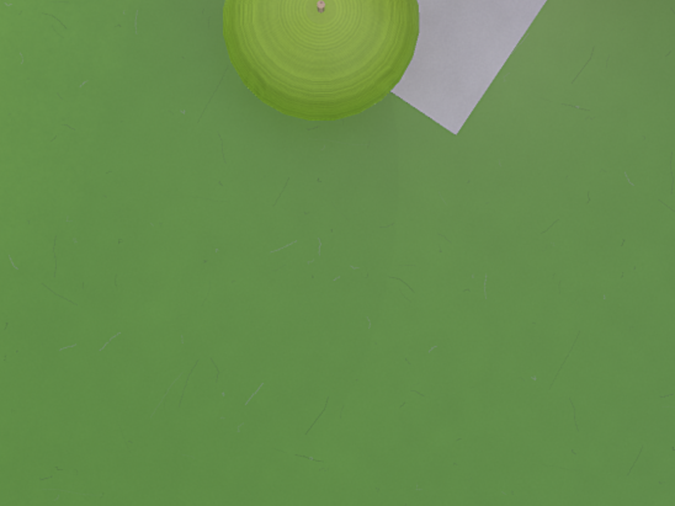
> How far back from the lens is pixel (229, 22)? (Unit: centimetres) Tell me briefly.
Close to 58.2 cm.
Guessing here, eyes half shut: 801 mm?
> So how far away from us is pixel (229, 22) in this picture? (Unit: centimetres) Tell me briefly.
Estimated at 58.2 cm.
